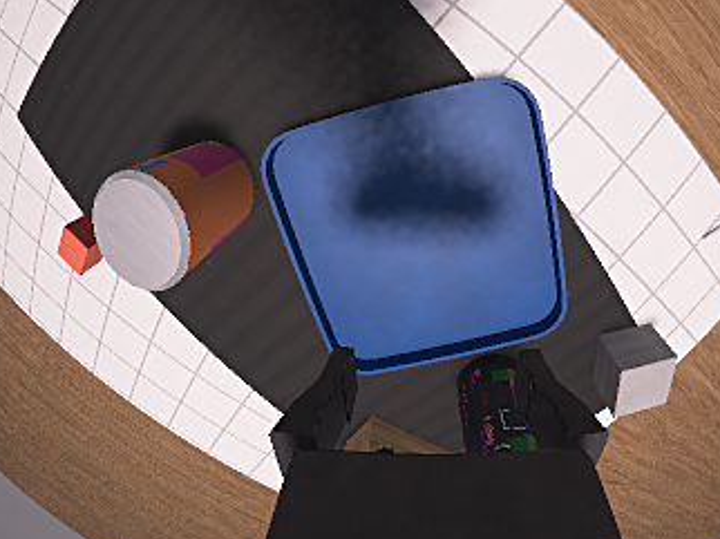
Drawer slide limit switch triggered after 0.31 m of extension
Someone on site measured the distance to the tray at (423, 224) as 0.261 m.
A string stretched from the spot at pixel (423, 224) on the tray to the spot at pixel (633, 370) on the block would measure 0.183 m.
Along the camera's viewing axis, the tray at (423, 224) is 0.261 m out.
